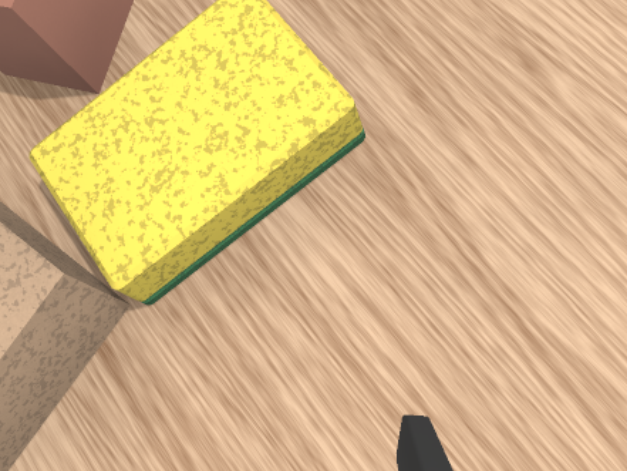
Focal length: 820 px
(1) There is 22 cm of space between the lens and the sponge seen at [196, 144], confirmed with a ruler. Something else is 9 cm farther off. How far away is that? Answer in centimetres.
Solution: 31
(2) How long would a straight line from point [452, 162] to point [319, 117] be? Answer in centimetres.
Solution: 4
